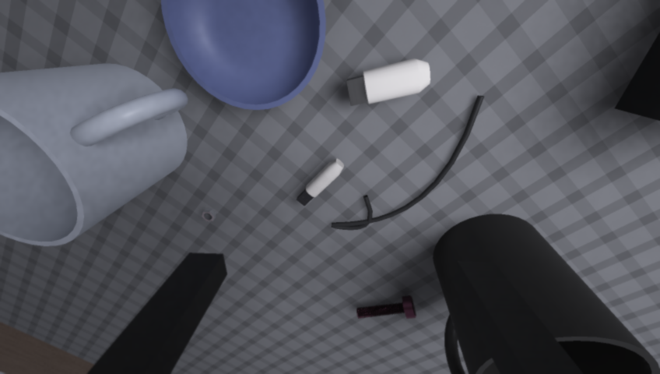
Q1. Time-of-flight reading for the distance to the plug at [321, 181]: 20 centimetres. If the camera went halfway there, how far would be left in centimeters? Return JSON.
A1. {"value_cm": 10}

